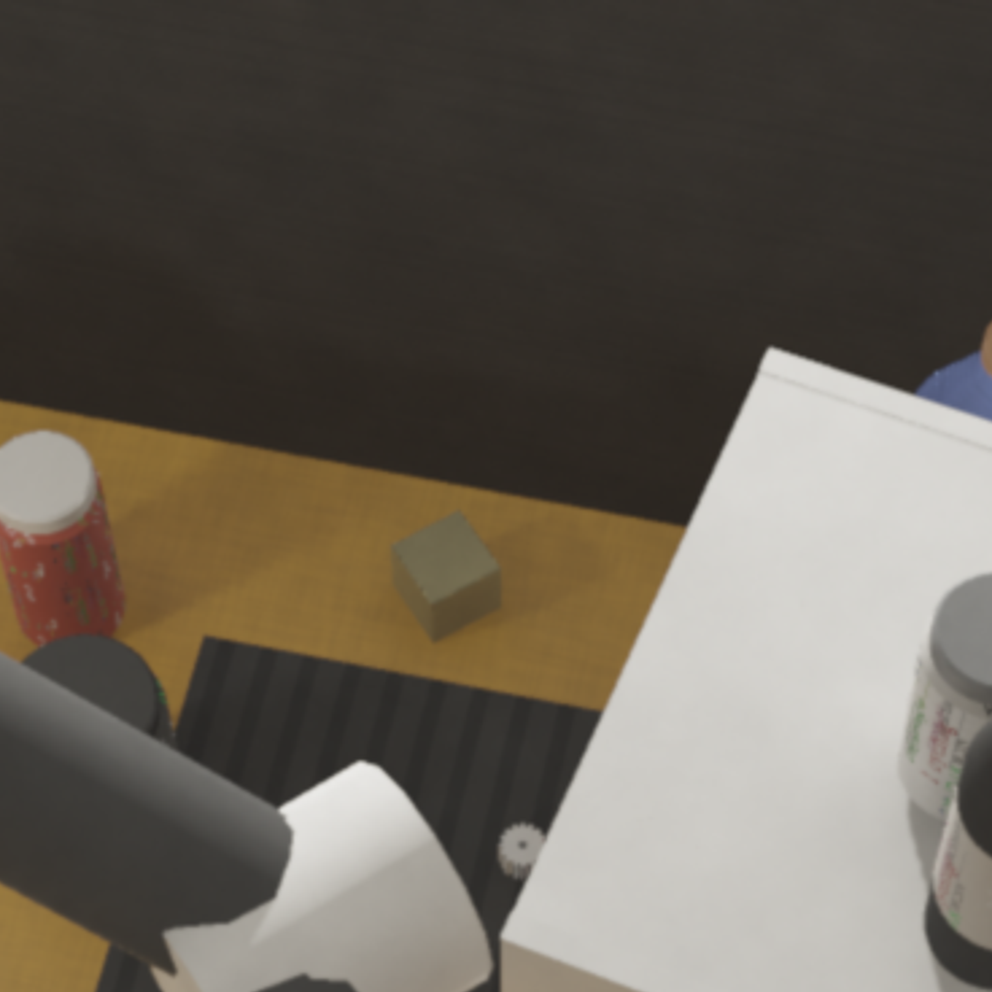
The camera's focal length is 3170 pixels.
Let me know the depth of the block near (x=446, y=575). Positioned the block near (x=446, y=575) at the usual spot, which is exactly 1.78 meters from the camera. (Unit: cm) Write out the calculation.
Distance from the camera ≈ 178.0 cm, as given
So the depth is 178.0 cm.
